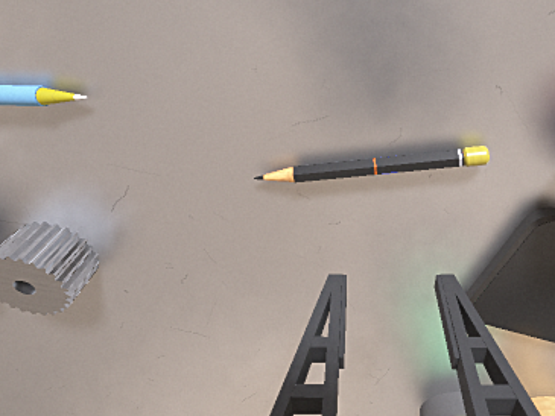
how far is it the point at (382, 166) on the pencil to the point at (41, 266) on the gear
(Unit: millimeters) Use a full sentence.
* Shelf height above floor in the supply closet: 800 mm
From the point at (382, 166) on the pencil to the point at (41, 266) on the gear it is 152 mm.
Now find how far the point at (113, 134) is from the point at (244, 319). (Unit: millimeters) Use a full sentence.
The straight-line distance between the point at (244, 319) and the point at (113, 134) is 121 mm.
